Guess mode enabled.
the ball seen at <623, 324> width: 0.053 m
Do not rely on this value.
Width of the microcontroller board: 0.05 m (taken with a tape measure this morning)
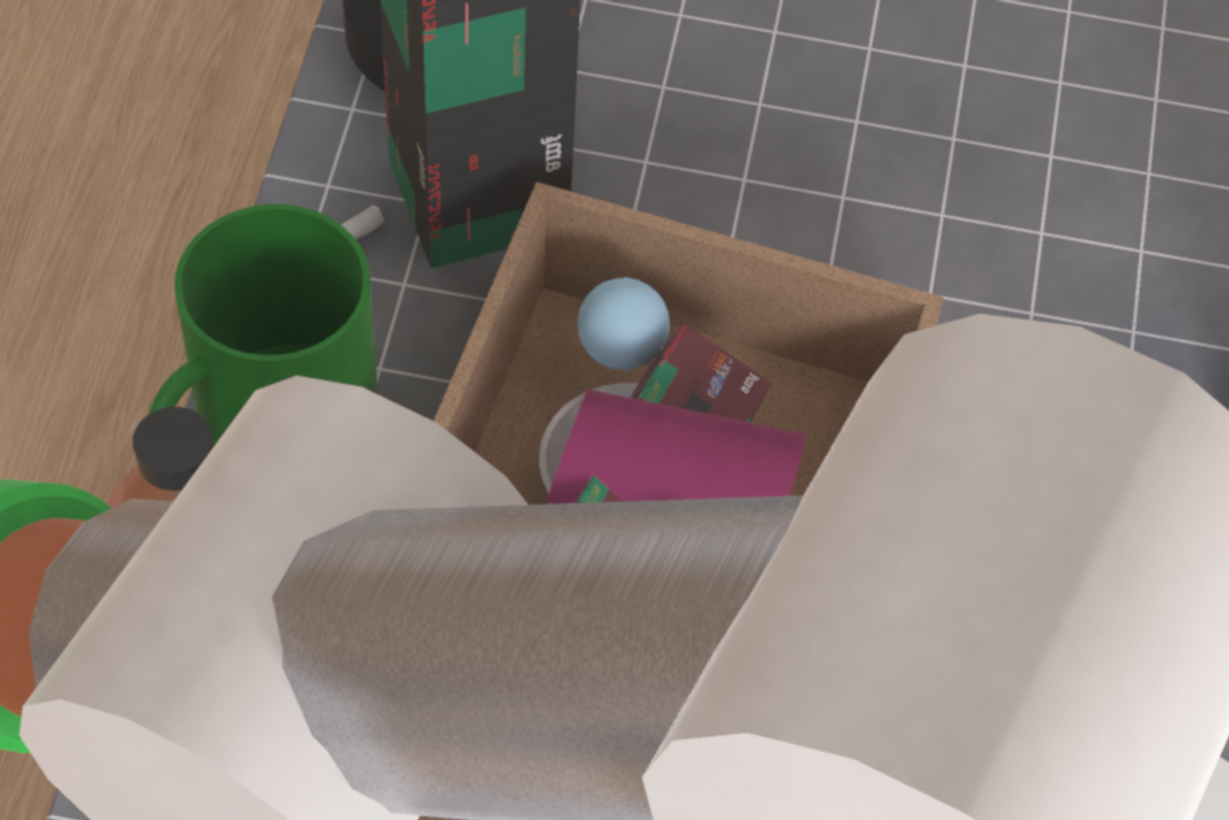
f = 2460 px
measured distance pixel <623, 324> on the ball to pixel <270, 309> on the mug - 0.174 m
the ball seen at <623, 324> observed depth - 1.125 m
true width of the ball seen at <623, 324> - 0.041 m
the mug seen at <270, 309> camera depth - 1.168 m
